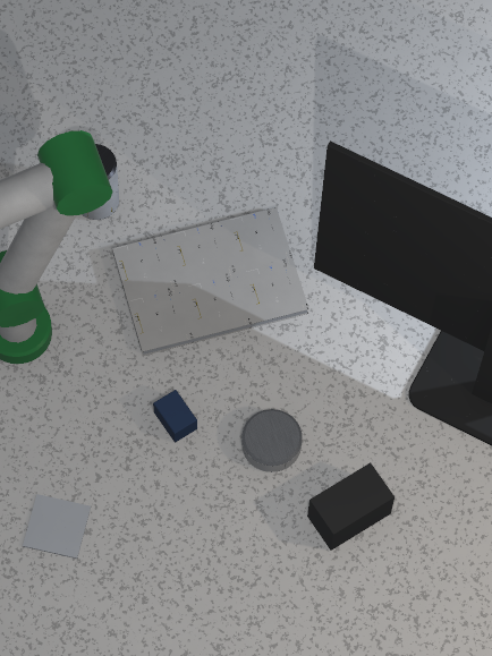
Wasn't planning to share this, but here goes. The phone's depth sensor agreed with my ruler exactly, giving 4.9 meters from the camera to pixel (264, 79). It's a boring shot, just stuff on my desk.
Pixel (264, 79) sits 4.9 meters from the camera.
